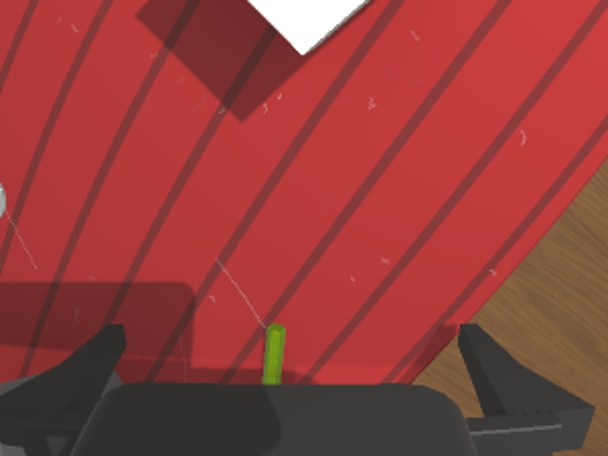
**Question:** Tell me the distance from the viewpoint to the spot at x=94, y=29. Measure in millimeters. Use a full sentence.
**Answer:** The spot at x=94, y=29 has a depth from the camera of 148 mm.

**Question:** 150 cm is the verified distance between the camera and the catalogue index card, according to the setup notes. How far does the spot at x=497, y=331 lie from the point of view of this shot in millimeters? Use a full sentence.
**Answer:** The spot at x=497, y=331 is at a depth of 1162 mm.

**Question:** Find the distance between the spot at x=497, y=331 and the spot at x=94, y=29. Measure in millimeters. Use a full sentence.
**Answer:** The vector from the spot at x=497, y=331 to the spot at x=94, y=29 has a length of 1174 mm.

